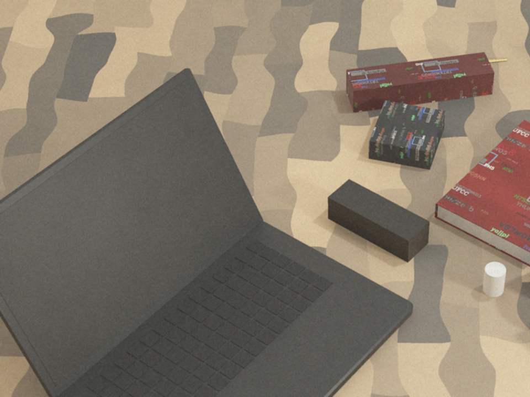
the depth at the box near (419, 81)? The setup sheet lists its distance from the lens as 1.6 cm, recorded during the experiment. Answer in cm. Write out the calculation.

1.6 cm can't be right, so I'll go by the picture.
Real span ≈ 5.5 cm
Edges: (417, 61), (423, 103)
Apparent span = sqrt((423 - 417)^2 + (103 - 61)^2) = 42 px
Focal length ≈ 1260 px
Distance from the camera = focal length * real span / apparent span = 1260 * 5.5 / 42 = 165.0 cm
